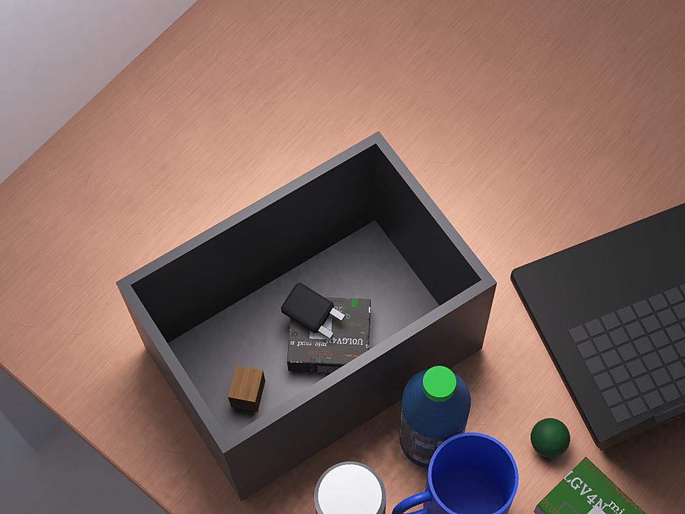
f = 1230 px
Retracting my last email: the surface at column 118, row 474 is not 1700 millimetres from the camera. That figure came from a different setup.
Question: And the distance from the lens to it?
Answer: 1914 millimetres.

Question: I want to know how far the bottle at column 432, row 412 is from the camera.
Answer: That's 1129 millimetres.

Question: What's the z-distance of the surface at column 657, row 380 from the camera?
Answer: It's roughly 1273 millimetres from the lens.

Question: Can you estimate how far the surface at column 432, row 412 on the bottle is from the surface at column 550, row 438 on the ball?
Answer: Looks like 160 millimetres.

